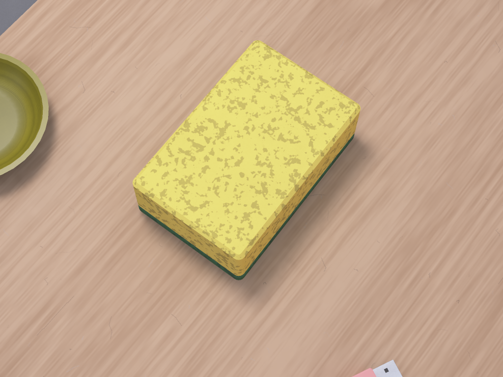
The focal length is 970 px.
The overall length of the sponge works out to 108 mm.
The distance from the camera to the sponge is 479 mm.
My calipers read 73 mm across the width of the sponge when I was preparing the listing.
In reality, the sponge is 73 mm wide.
